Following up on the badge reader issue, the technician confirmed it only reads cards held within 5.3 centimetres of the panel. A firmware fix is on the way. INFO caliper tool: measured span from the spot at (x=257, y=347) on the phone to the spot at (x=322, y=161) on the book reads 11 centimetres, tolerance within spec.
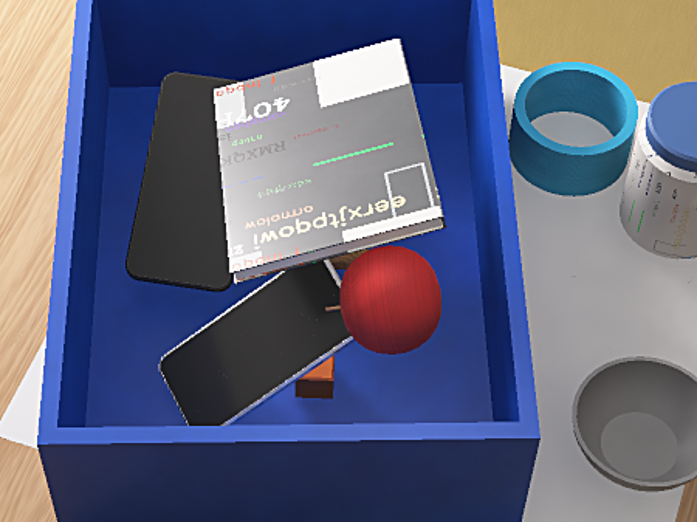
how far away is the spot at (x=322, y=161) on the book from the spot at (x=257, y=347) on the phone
The stated value is 11 centimetres.
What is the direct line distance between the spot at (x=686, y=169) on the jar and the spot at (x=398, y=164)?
I get 17.3 centimetres.
